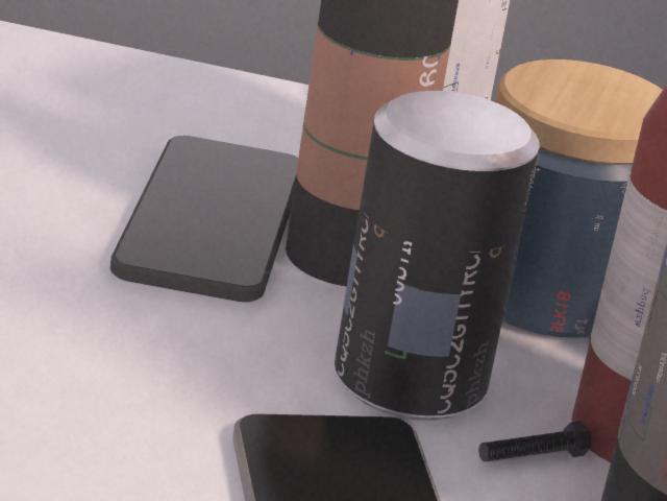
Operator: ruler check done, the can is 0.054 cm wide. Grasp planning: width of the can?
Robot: About 6.4 cm, going by the photo. Is 0.054 cm a typo?
